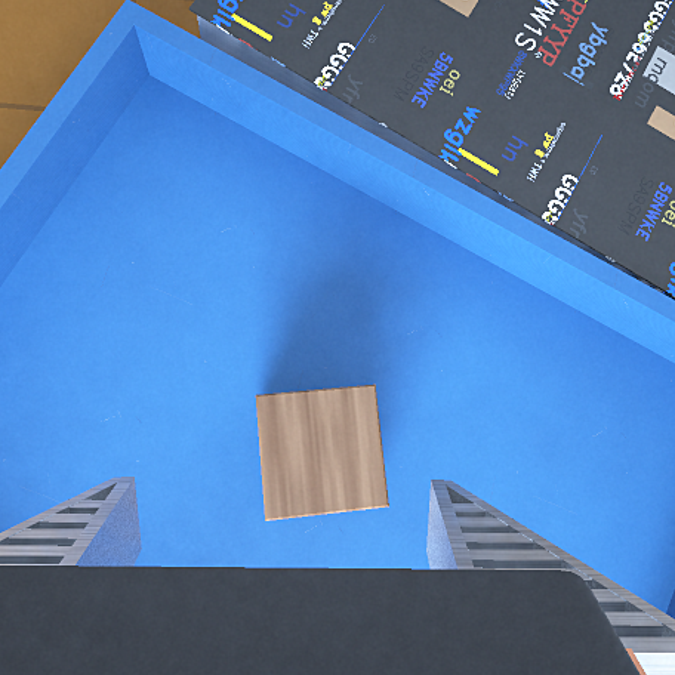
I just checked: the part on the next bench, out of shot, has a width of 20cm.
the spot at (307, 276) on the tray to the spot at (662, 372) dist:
15cm
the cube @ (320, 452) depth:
18cm
